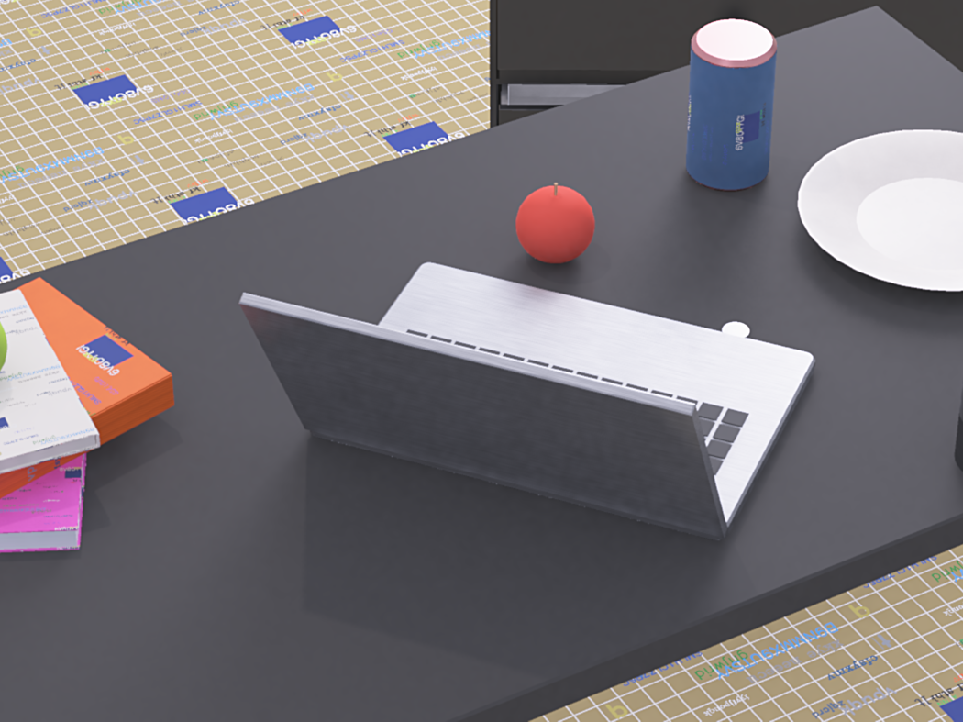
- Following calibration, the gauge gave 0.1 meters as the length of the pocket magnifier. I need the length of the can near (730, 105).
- 0.13 meters
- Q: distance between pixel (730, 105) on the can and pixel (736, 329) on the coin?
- 0.2 meters
